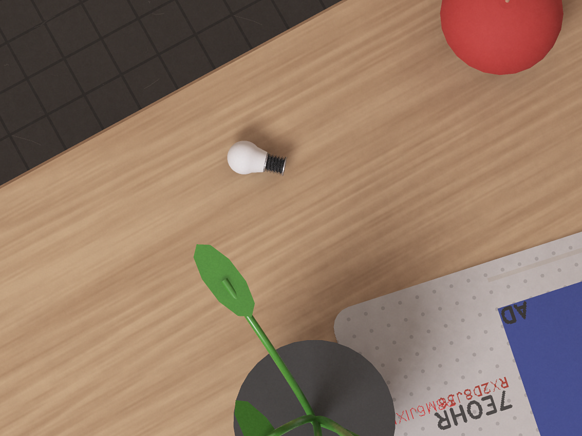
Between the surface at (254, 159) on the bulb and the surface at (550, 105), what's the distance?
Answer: Looks like 0.18 m.
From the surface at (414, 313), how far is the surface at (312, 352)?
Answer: I'd say 0.104 m.
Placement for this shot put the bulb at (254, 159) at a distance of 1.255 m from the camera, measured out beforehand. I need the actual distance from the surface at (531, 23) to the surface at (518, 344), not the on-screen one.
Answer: 0.188 m
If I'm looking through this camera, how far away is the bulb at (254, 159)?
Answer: 1.255 m.
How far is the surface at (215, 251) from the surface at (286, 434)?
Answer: I get 0.124 m.
